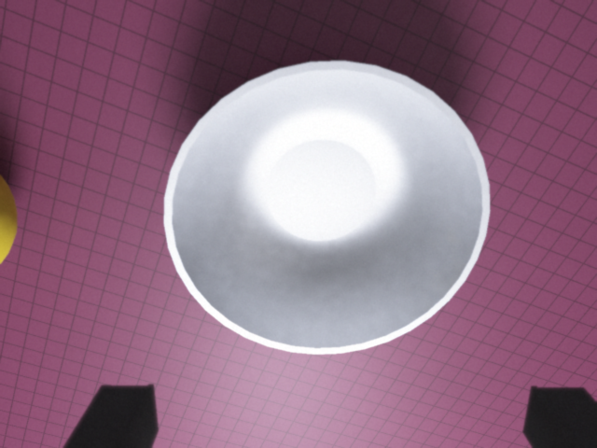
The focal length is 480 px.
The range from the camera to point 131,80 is 21.4 cm.
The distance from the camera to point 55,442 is 31.6 cm.
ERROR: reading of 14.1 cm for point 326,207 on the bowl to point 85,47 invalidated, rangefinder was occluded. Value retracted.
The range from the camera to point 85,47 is 20.7 cm.
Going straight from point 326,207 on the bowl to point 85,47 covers 12.9 cm.
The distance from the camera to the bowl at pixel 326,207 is 24 cm.
